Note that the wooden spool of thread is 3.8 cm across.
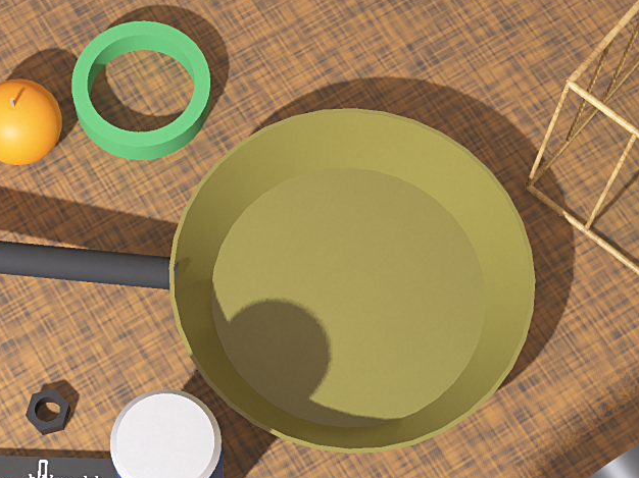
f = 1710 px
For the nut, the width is 2.9 cm.
